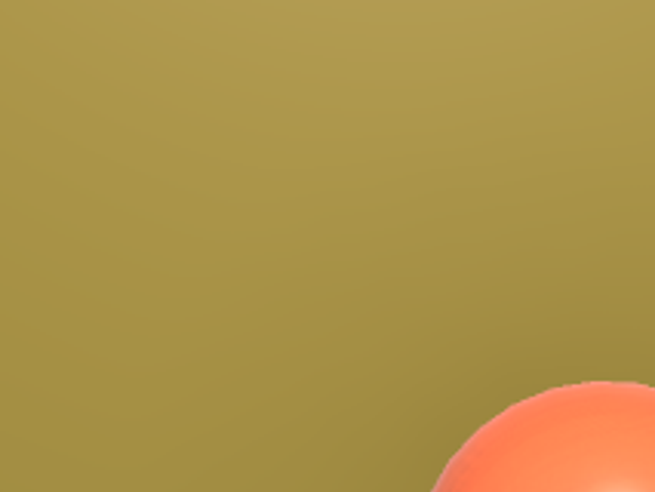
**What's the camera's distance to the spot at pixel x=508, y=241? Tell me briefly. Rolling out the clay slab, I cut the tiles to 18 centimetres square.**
Close to 16.5 centimetres.

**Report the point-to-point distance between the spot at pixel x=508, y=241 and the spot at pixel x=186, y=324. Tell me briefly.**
Roughly 4.1 centimetres.

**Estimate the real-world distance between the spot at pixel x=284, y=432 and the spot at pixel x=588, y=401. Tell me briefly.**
It's about 4.4 centimetres.

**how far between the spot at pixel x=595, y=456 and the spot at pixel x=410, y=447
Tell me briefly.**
About 4 centimetres, straight-line.

